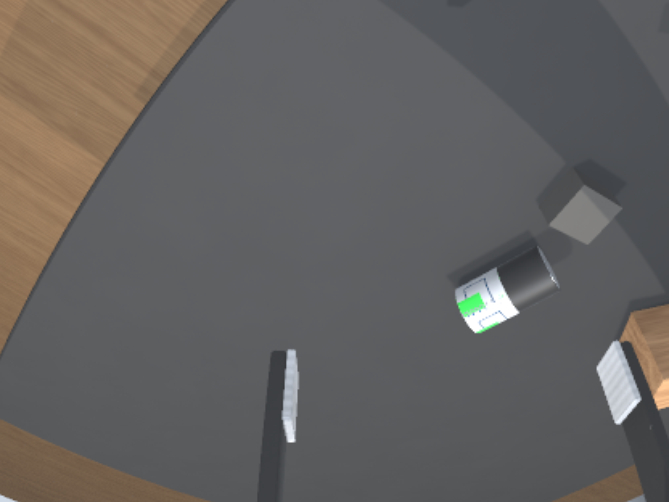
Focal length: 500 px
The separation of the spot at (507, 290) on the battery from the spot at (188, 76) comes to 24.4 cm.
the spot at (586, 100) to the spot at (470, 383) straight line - 30 cm
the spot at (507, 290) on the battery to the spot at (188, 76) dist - 24.4 cm
